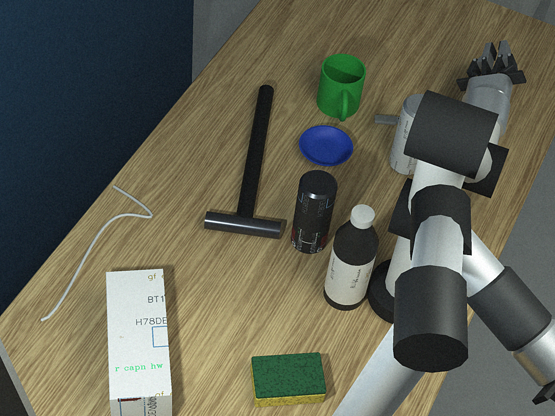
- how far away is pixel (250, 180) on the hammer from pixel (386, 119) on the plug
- Approximately 27.3 cm.
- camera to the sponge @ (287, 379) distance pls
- Approximately 130.8 cm.
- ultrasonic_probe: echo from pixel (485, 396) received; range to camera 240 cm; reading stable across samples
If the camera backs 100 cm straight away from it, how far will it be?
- 340 cm.
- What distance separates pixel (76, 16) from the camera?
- Approximately 181.1 cm.
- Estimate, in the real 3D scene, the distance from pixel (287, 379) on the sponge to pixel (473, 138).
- Approximately 44.1 cm.
